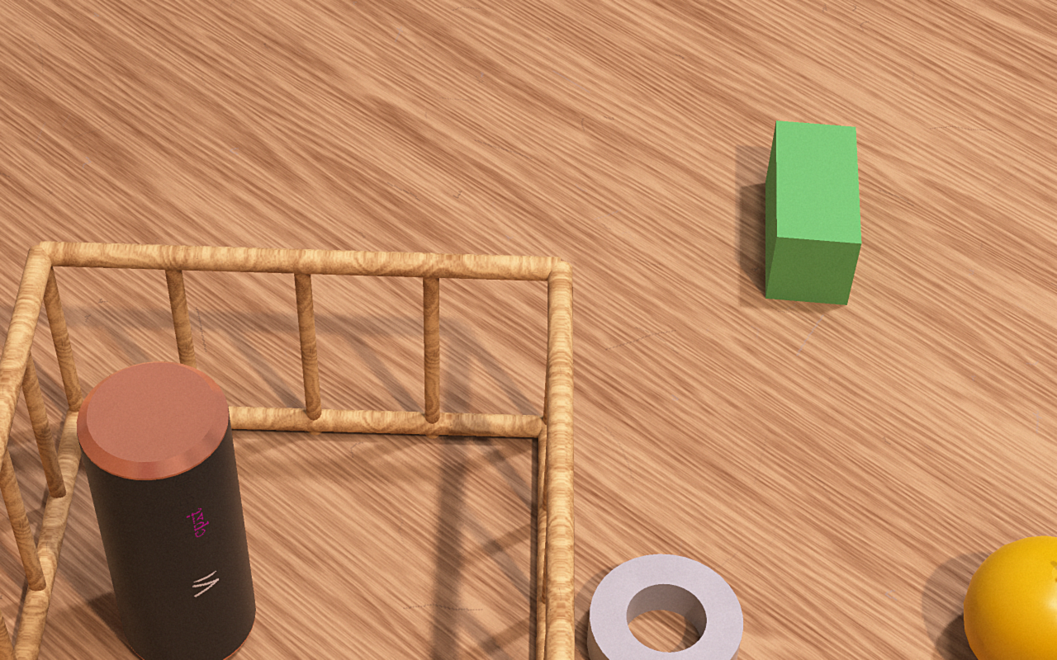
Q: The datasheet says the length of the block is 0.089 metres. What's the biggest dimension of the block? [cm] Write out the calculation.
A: Actual size = 8.9 cm, as given
There's nothing to calculate: the length is 8.9 cm.
